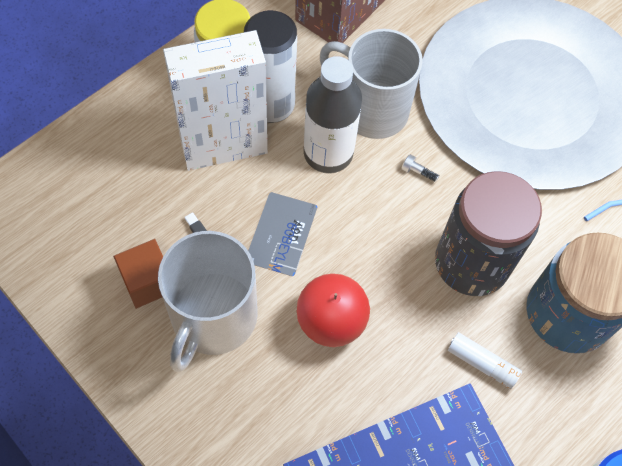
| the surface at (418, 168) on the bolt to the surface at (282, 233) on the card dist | 6 inches. |
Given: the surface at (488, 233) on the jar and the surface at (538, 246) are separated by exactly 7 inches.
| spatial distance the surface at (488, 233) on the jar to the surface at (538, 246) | 7 inches. |
